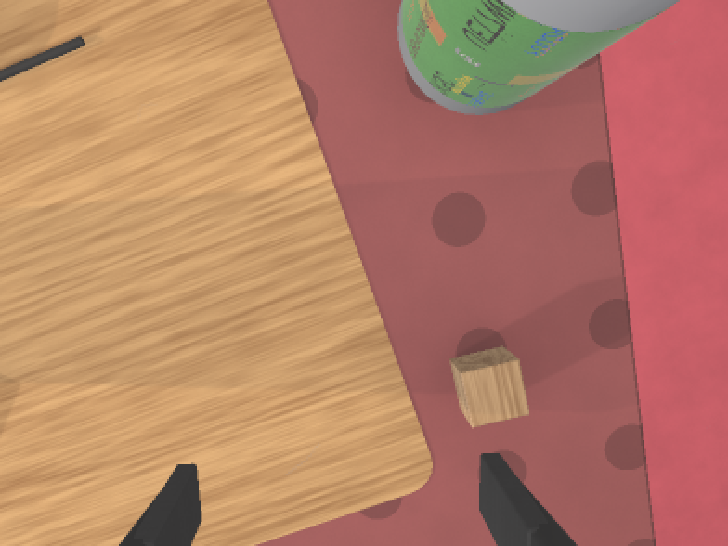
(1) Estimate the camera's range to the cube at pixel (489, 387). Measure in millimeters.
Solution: I'd say 210 millimetres.
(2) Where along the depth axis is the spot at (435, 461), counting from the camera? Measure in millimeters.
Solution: Around 236 millimetres.
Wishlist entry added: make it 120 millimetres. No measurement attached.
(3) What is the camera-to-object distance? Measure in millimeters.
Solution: The depth is 236 millimetres.
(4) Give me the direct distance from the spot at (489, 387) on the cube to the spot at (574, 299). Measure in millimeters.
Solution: Close to 54 millimetres.
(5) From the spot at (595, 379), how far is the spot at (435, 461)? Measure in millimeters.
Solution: Just about 75 millimetres.
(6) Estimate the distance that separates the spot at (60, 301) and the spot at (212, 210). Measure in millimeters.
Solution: About 74 millimetres, straight-line.
